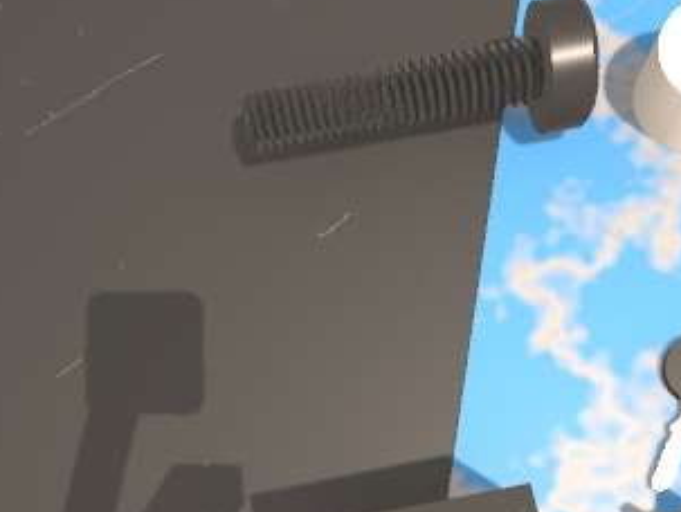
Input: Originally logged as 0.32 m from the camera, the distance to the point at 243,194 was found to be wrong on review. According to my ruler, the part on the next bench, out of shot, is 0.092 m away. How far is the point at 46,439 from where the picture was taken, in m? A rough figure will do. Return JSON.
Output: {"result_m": 0.22}
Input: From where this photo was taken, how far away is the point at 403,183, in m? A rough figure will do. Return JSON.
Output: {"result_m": 0.24}
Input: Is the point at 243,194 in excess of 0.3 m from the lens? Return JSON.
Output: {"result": false}
